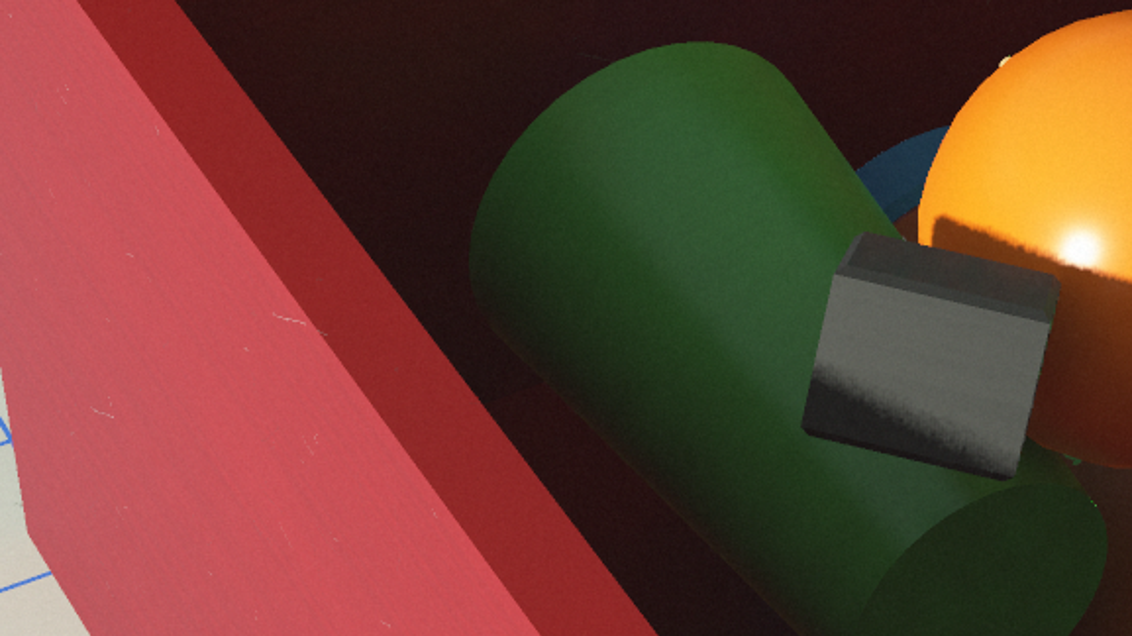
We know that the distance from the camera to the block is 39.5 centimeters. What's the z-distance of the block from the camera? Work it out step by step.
Distance ≈ 39.5 cm (your figure)
Answer: 39.5 cm
